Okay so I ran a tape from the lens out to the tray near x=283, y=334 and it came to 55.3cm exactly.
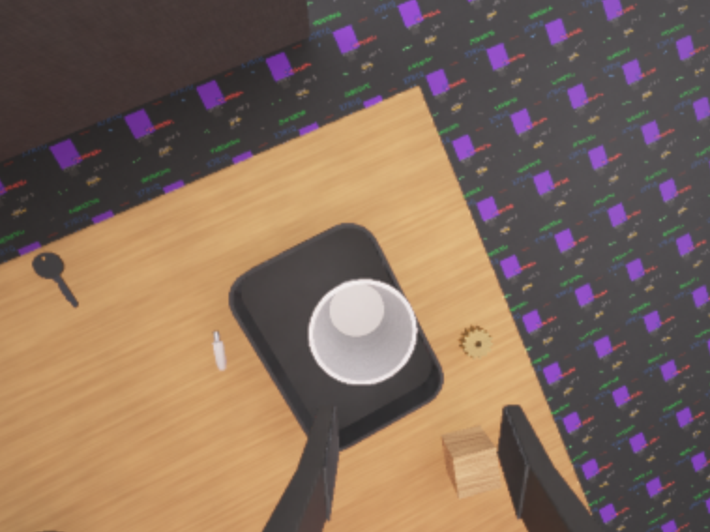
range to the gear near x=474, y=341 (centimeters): 55.1
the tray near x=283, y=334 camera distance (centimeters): 55.3
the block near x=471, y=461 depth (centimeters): 52.9
